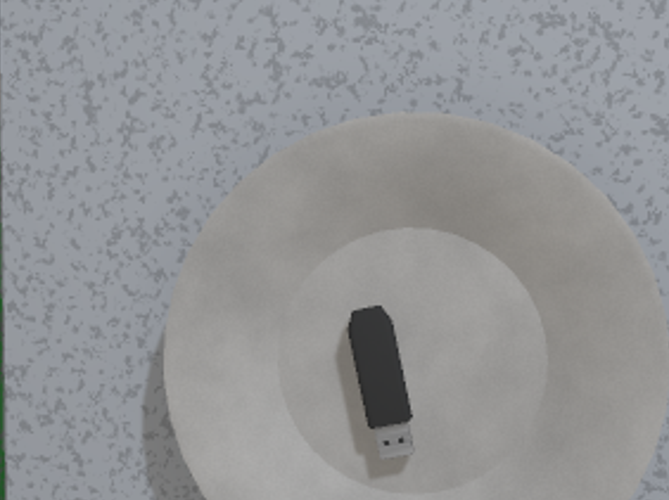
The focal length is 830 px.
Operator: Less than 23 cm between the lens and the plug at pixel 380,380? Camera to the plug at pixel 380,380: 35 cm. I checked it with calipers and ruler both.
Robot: no
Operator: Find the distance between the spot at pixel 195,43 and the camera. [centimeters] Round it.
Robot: The depth is 38 cm.
